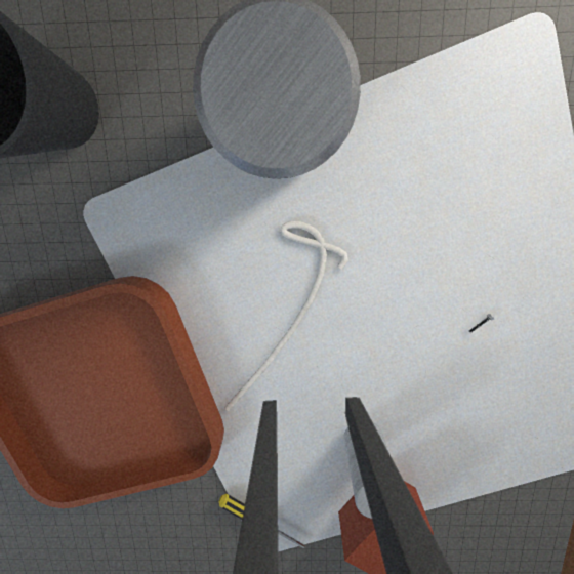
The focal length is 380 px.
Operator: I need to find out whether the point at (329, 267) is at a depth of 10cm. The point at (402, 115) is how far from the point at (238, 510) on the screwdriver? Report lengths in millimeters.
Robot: Somewhere around 350 millimeters.
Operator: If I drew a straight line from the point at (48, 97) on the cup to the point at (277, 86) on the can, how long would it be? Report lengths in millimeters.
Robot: approx 131 millimeters
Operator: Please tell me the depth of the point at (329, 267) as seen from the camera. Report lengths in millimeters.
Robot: I'd estimate 291 millimeters.
